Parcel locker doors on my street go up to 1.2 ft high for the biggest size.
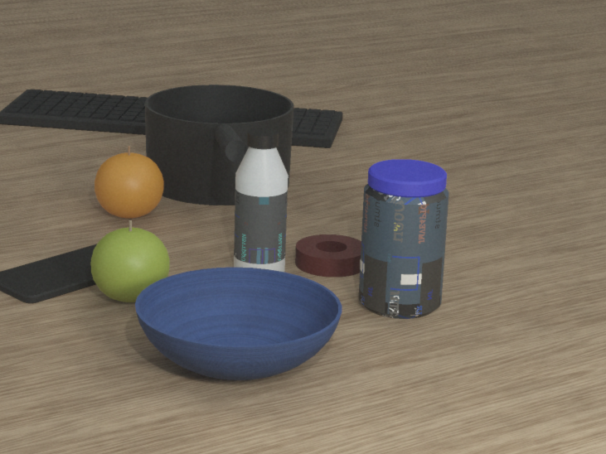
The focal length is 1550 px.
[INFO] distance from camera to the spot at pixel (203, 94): 6.1 ft
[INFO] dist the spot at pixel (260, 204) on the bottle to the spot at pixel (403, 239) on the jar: 0.5 ft
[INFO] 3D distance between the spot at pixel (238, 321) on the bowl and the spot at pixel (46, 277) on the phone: 0.7 ft
